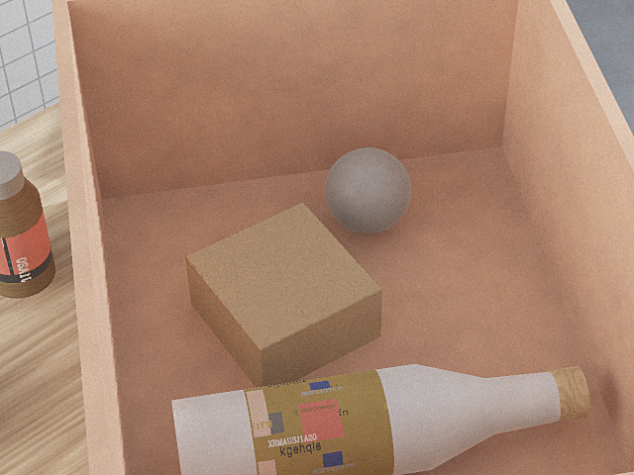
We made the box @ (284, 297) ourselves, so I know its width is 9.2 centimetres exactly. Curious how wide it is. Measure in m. 0.092
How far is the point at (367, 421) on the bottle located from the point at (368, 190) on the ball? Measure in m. 0.174
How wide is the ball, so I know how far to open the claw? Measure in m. 0.052
